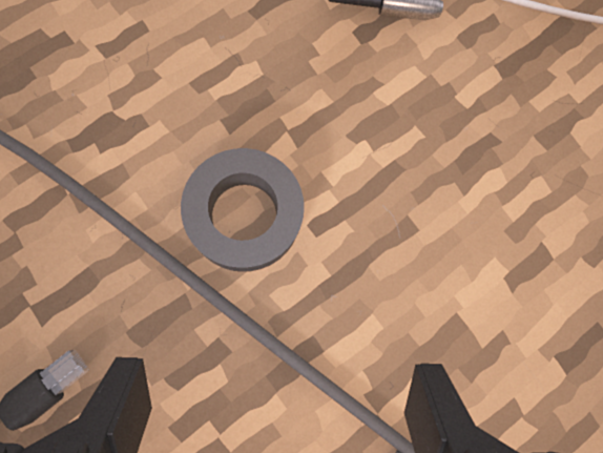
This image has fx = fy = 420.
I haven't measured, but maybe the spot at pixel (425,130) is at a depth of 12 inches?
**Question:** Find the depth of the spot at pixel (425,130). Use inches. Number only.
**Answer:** 9.1

